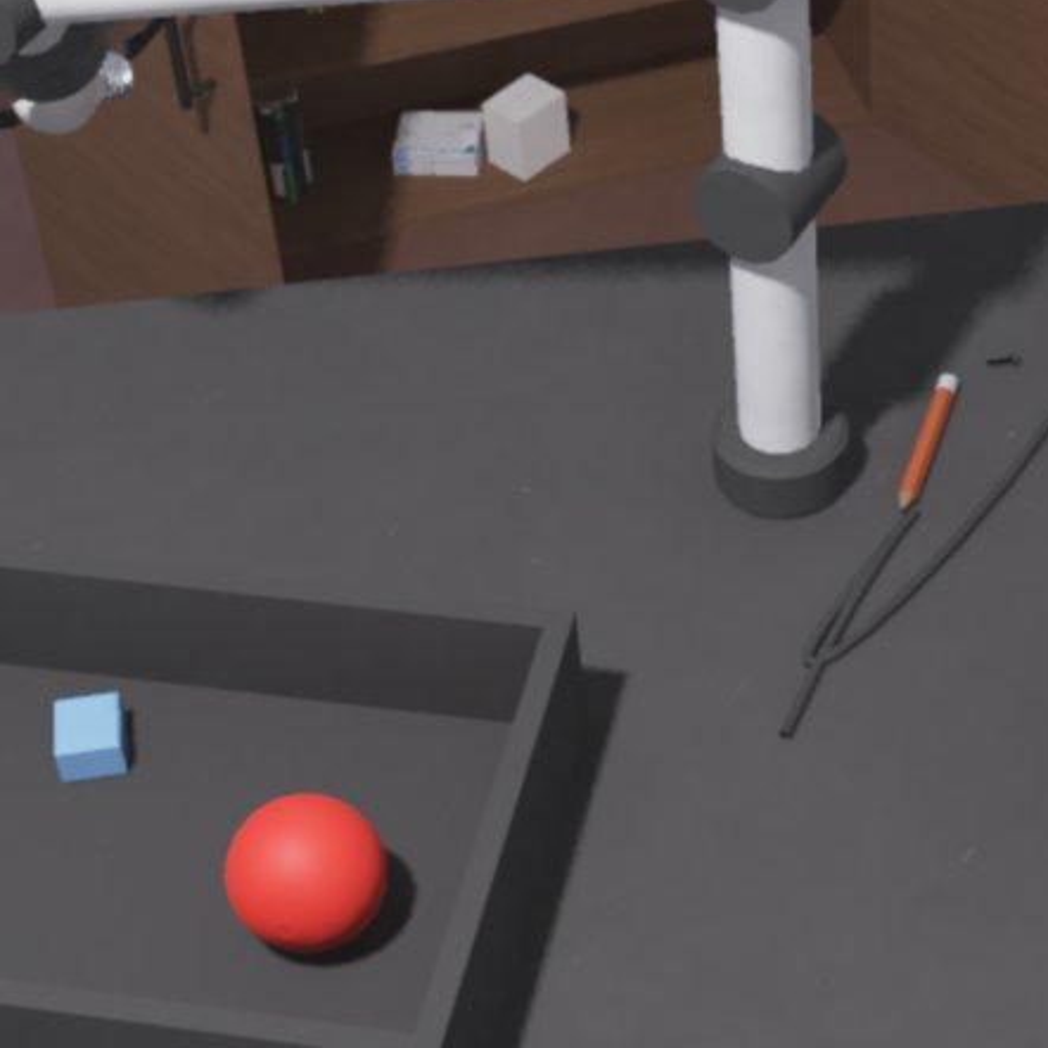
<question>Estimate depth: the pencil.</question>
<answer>Approx. 1.6 meters</answer>
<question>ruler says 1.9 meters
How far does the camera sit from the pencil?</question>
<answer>1.9 meters</answer>
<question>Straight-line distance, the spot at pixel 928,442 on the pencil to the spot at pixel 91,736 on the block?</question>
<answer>Approx. 0.5 meters</answer>
